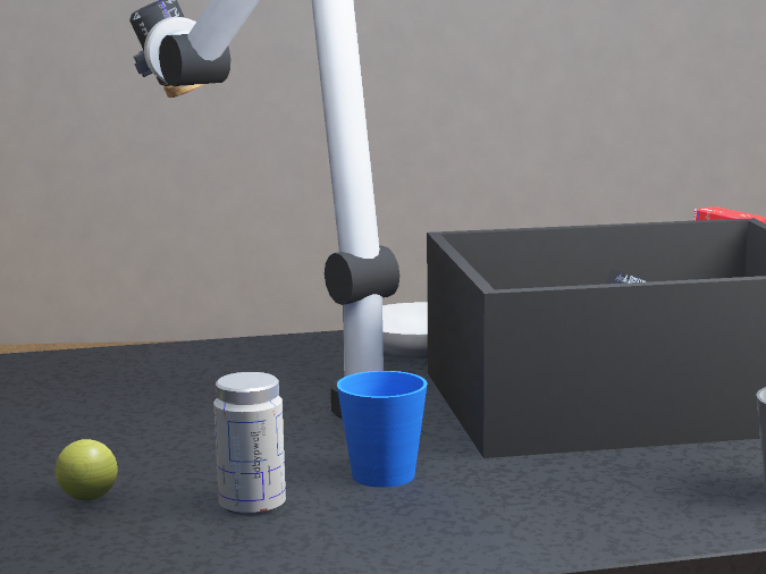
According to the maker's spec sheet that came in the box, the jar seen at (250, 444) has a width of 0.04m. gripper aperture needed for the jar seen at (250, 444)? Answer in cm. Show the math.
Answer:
Real span ≈ 4.0 cm (your figure)
There's nothing to calculate: the width is 4.0 cm.
